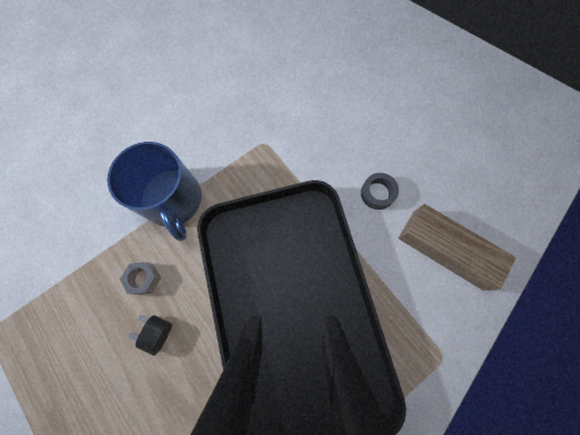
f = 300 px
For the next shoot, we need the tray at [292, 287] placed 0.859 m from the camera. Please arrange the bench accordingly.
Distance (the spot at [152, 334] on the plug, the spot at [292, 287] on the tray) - 0.178 m
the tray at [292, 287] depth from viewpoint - 0.395 m
